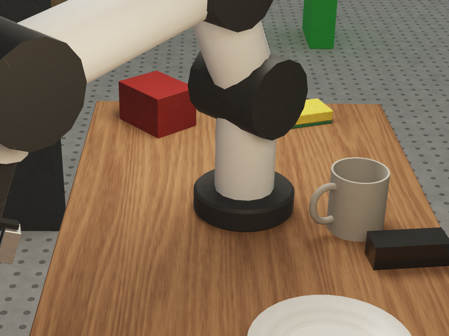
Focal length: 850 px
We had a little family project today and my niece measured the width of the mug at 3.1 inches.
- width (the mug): 3.1 inches
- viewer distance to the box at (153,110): 43.2 inches
